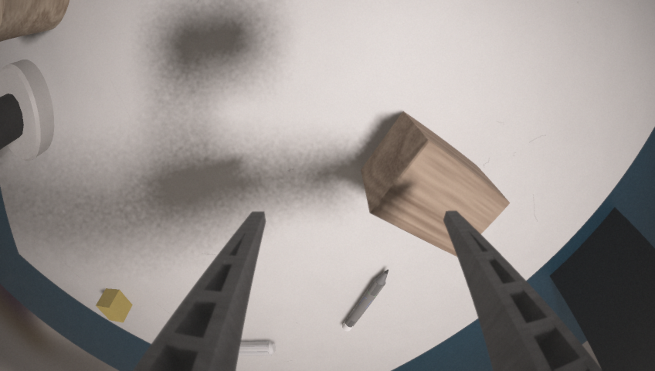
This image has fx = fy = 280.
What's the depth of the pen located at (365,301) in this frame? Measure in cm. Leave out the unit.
23
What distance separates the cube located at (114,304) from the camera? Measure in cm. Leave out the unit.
24.1
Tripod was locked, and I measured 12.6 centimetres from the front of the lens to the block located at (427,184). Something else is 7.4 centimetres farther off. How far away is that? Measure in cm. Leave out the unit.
20
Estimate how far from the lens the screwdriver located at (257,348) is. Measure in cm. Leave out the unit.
27.8
